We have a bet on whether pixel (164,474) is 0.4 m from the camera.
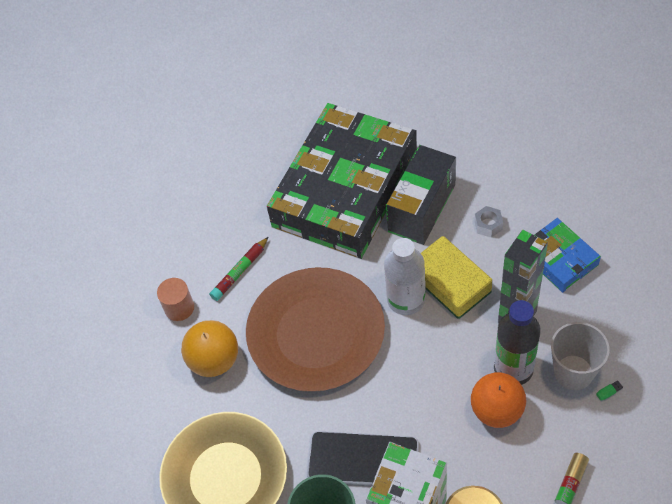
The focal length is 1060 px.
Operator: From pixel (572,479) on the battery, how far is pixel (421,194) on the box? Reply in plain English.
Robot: The segment joining pixel (572,479) on the battery and pixel (421,194) on the box has a length of 0.46 m.
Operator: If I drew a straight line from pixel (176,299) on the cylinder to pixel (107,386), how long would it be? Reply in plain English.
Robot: Between pixel (176,299) on the cylinder and pixel (107,386), the distance is 0.16 m.
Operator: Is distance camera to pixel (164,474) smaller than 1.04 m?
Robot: No.
